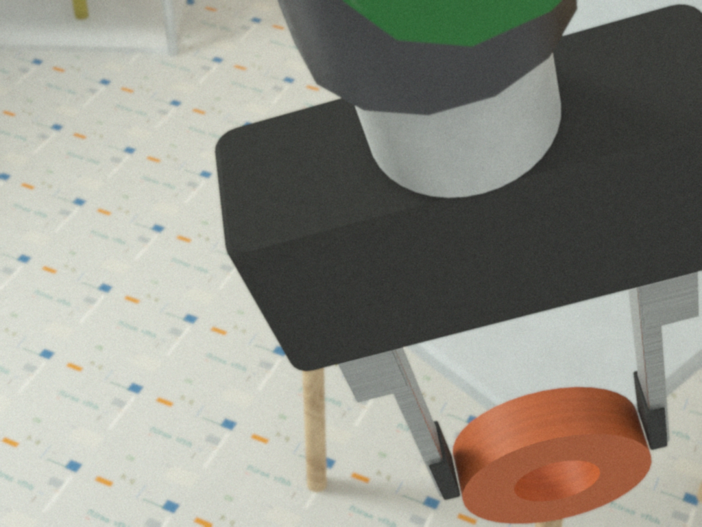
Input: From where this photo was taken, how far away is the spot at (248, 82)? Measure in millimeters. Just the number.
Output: 2444
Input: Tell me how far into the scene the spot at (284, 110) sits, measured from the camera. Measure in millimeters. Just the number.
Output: 2377
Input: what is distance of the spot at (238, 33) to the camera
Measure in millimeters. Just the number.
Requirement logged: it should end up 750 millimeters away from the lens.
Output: 2566
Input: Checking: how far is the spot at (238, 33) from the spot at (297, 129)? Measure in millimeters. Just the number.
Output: 2295
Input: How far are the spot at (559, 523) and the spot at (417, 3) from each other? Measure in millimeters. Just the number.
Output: 1172
